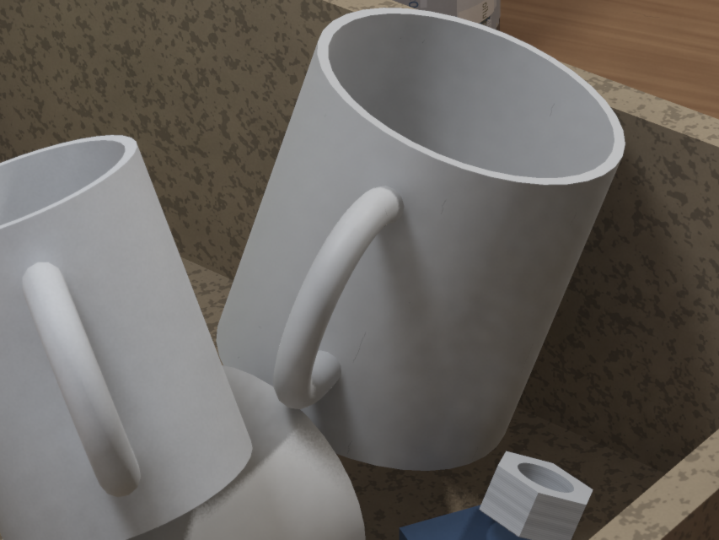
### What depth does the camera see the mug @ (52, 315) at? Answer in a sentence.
The scene depth at the mug @ (52, 315) is 65 centimetres.

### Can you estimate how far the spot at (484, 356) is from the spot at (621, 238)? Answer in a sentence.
The 3D distance between the spot at (621, 238) and the spot at (484, 356) comes to 7.6 centimetres.

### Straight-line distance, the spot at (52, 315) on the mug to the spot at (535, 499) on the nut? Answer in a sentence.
Going straight from the spot at (52, 315) on the mug to the spot at (535, 499) on the nut covers 16.9 centimetres.

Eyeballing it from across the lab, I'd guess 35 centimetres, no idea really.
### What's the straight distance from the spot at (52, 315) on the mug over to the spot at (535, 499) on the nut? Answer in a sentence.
From the spot at (52, 315) on the mug to the spot at (535, 499) on the nut it is 16.9 centimetres.

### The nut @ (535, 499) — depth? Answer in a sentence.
The nut @ (535, 499) is at a depth of 76.4 centimetres.

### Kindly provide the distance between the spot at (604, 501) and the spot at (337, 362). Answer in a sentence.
A string stretched from the spot at (604, 501) to the spot at (337, 362) would measure 11.8 centimetres.

